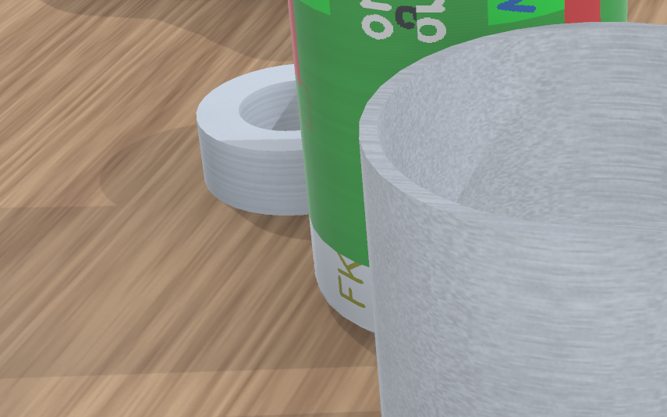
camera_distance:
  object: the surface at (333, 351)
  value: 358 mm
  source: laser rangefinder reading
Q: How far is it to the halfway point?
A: 179 mm
